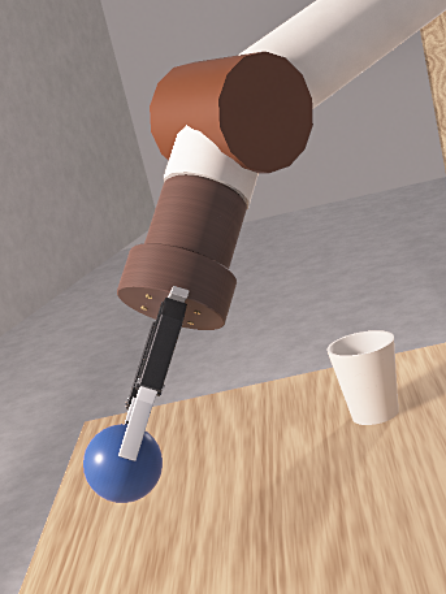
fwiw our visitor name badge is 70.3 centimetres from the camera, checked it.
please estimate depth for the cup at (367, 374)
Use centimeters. 127.1 centimetres, roughly.
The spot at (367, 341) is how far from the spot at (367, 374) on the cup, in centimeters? That's roughly 7.5 centimetres.
